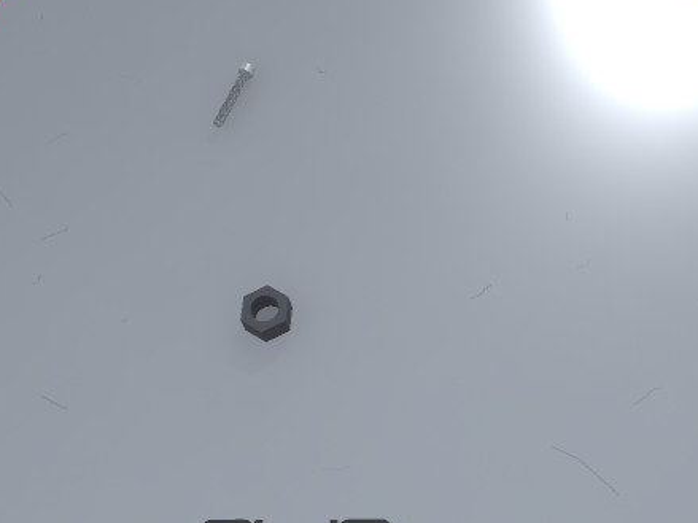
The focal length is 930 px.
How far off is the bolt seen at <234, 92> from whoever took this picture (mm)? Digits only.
378

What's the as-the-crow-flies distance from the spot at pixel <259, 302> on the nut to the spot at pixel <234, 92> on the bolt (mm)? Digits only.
98

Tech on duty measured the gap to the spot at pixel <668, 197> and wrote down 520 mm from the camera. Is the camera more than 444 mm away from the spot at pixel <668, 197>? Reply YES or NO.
YES.

